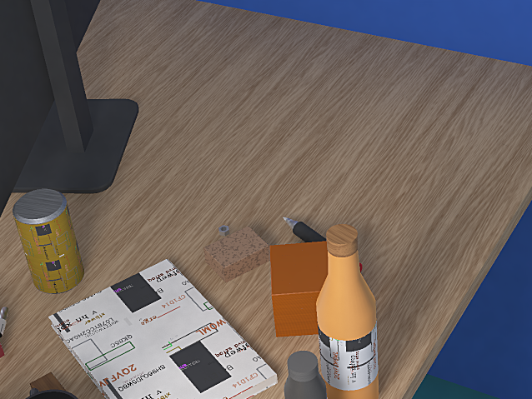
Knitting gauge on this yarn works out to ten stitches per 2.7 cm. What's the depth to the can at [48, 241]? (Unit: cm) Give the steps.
Real span ~ 6.3 cm
Edges: (24, 248), (74, 234)
Span in pixels = sqrt((74 - 24)**2 + (248 - 234)**2) = 52 px
Focal length ~ 1150 px
Depth = focal length * real span / span in pixels = 1150 * 6.3 / 52 = 139.3 cm
